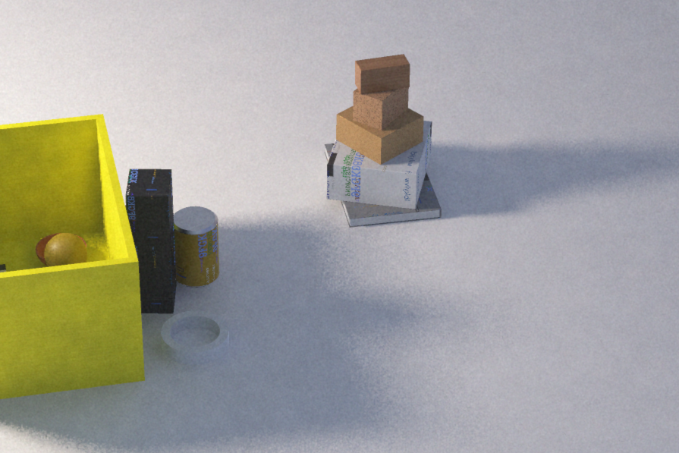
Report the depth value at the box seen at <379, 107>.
3.55 m.

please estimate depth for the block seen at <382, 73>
3.55 m.

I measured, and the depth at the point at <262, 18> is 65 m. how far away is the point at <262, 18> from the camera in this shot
65 m can't be right. It looks like about 4.15 m.

